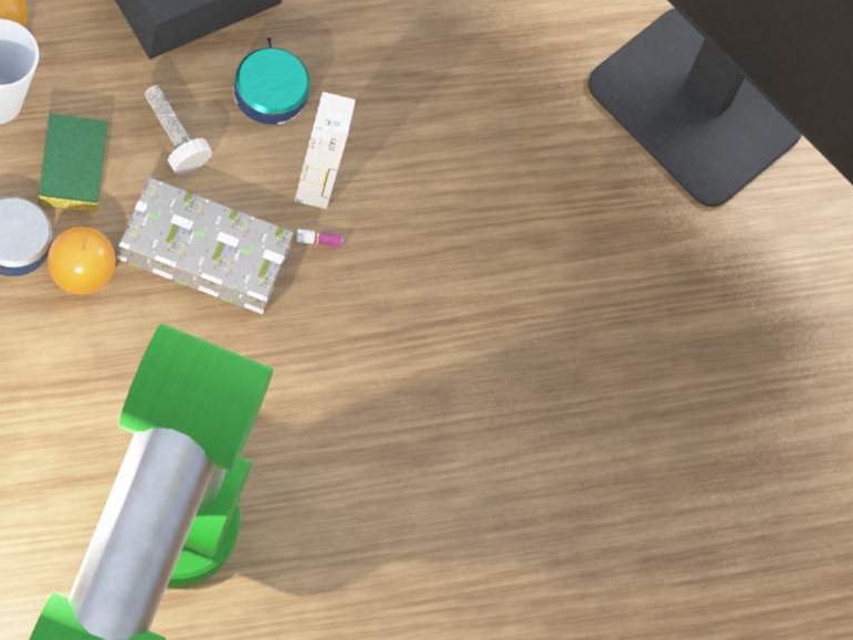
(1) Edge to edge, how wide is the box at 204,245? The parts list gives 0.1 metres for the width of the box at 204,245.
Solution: 0.1 metres
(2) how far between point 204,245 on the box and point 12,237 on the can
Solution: 0.21 metres
